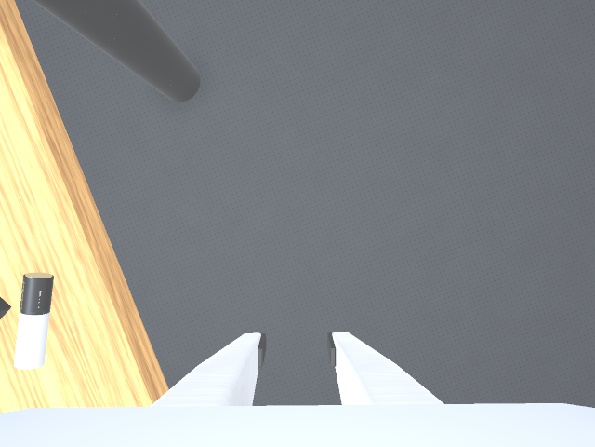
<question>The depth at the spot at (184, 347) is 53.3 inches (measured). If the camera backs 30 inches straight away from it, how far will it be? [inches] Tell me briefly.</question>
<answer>That would be 83.3 inches.</answer>
